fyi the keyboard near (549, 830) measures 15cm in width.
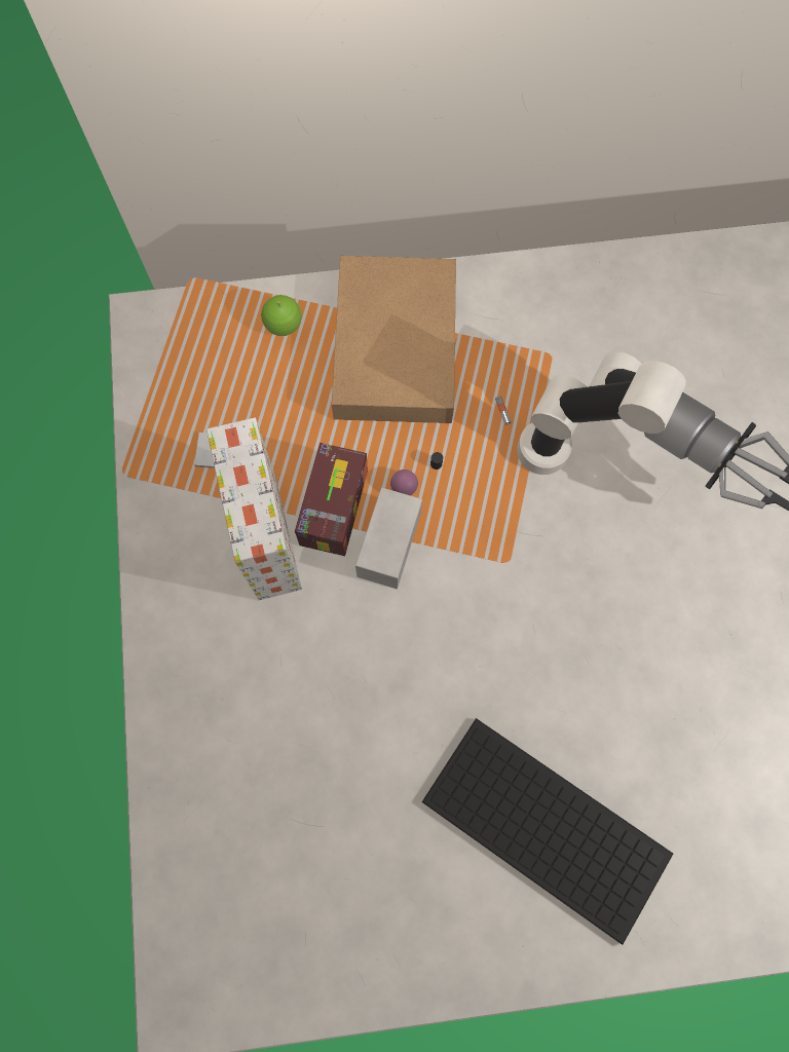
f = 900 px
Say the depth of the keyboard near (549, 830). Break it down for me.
Real span = 15.0 cm (given)
Endpoints: (520, 872), (578, 789)
Apparent span = sqrt((578 - 520)**2 + (872 - 789)**2) = 101 px
Distance from the camera = focal length * real span / apparent span = 900 * 15.0 / 101 = 133.7 cm
